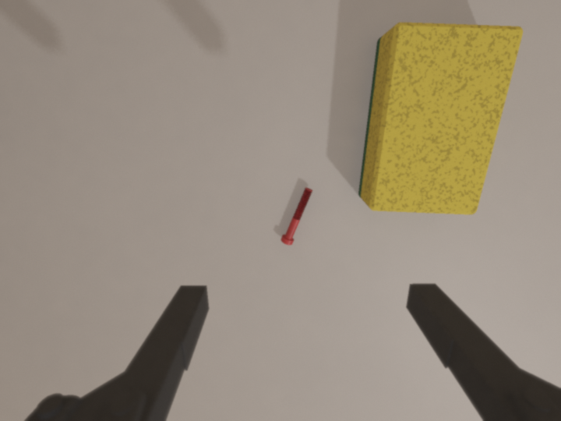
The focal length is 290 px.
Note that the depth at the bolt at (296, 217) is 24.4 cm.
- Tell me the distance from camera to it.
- 24.4 cm
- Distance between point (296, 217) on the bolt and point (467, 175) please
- 12.7 cm
